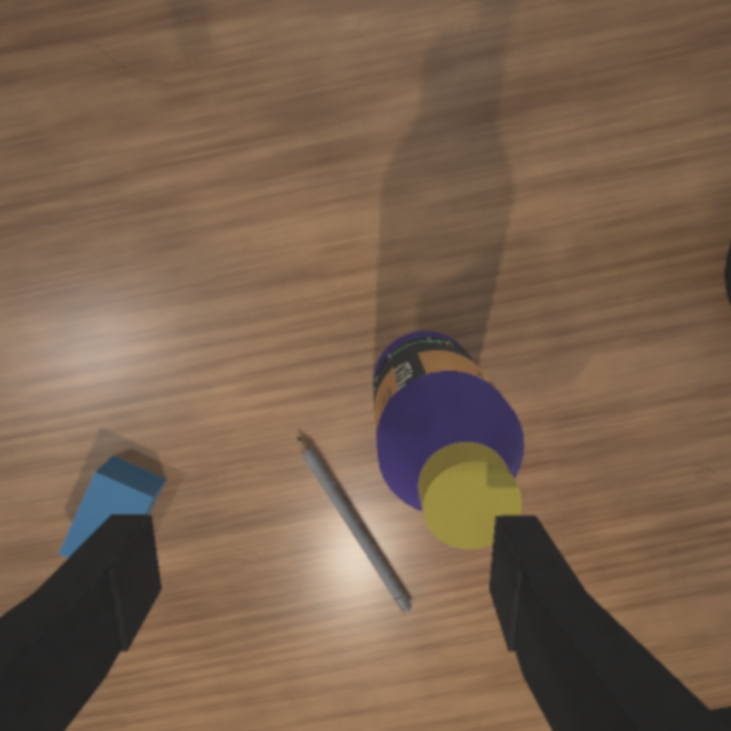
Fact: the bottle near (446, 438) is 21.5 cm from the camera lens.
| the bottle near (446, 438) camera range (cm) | 21.5 |
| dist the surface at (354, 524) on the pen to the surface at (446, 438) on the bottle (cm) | 19.2 |
